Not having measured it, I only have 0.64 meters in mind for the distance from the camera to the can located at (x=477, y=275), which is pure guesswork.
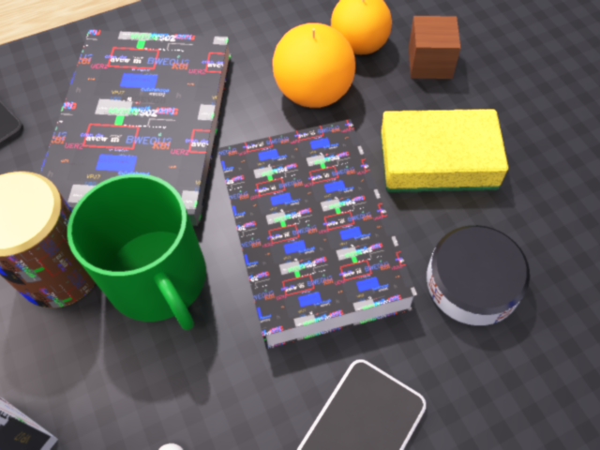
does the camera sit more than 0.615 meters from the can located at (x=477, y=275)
No.
